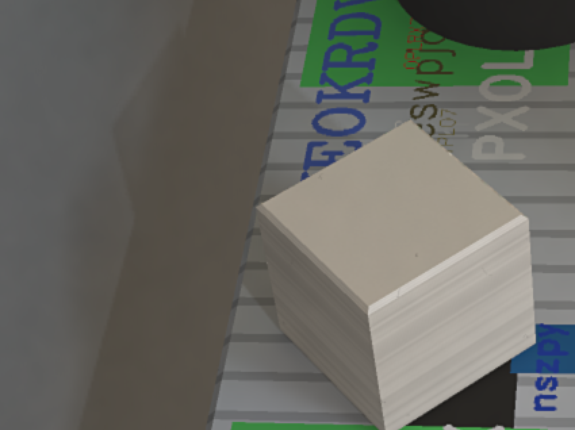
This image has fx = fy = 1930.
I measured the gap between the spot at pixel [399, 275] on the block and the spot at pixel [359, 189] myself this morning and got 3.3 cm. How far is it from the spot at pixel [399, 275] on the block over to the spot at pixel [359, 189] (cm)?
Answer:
3.3 centimetres
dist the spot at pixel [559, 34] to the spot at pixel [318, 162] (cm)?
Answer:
8.8 centimetres
